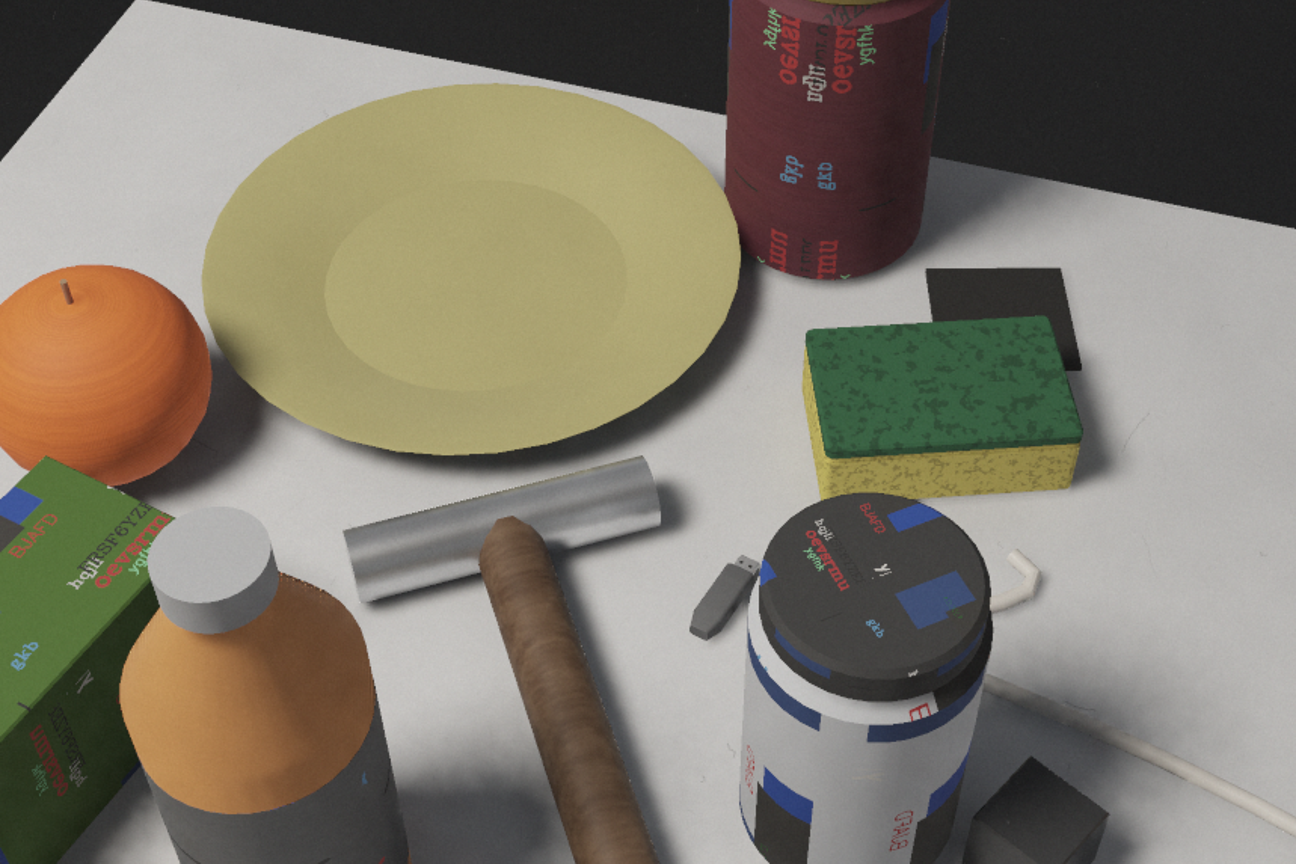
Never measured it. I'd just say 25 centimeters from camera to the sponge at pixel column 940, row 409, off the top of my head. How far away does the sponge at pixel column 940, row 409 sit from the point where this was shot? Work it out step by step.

Real size ≈ 6.8 cm
Endpoints: (937, 321), (947, 496)
Size in the image = sqrt((947 - 937)^2 + (496 - 321)^2) = 175 px
Focal length ≈ 1890 px
Distance = focal length * real size / size in the image = 1890 * 6.8 / 175 = 73.4 cm
